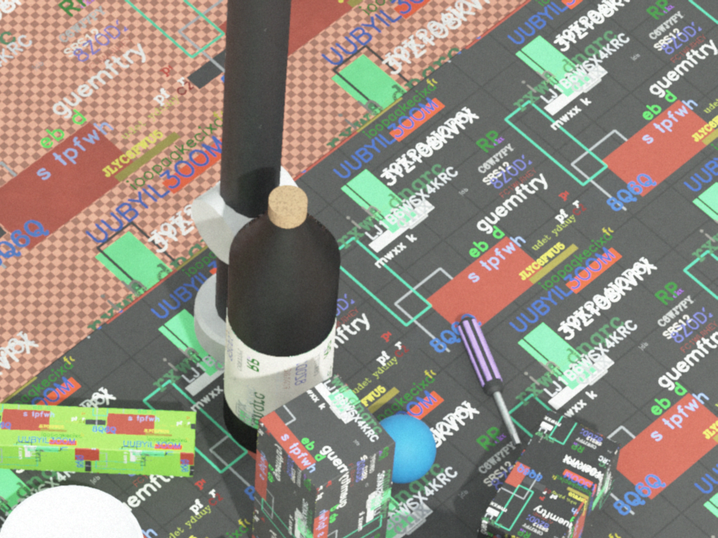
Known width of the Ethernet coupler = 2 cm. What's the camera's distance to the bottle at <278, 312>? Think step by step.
Actual size ≈ 8.6 cm
Opposite edges: (227, 317), (336, 322)
Size in the image = √((336 − 227)² + (322 − 317)²) = 109 px
Focal length ≈ 4110 px
Depth = focal length × actual size / size in the image = 4110 × 8.6 / 109 = 324.3 cm
